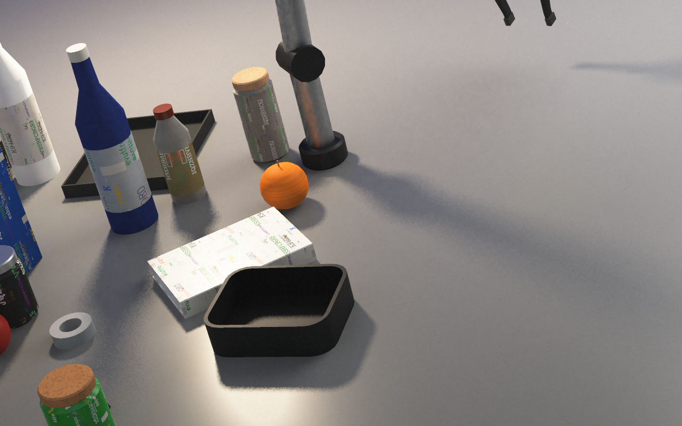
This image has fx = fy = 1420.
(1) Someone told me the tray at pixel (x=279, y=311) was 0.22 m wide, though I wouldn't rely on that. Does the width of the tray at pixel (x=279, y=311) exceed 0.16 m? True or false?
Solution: true
